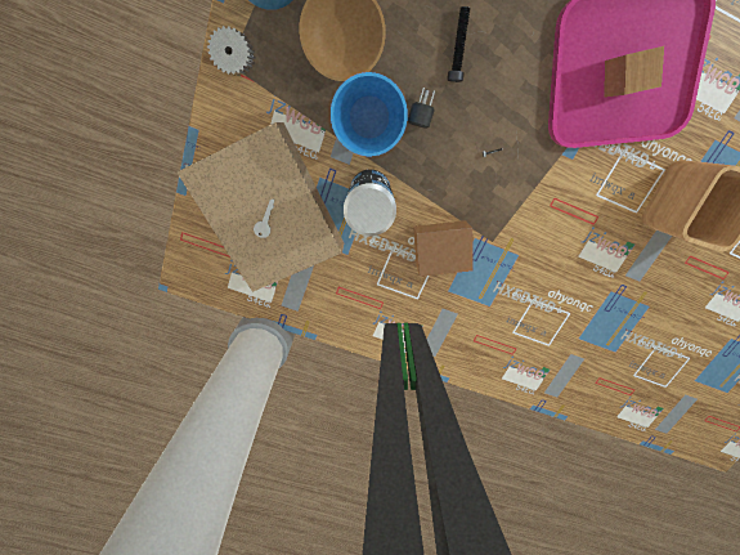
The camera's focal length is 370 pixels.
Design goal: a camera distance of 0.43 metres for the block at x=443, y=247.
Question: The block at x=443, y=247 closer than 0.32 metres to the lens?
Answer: No.

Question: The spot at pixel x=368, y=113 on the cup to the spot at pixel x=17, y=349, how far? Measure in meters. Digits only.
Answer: 2.01

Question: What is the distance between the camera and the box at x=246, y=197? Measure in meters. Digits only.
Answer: 0.45

